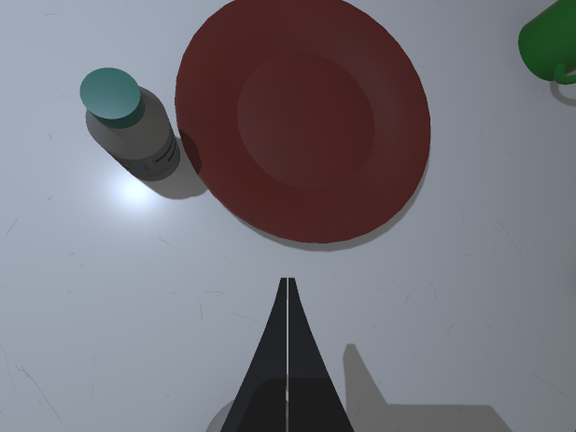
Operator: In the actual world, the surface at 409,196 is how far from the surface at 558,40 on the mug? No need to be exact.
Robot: approximately 11 in
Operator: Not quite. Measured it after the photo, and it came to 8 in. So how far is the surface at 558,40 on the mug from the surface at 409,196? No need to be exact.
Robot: 8 in
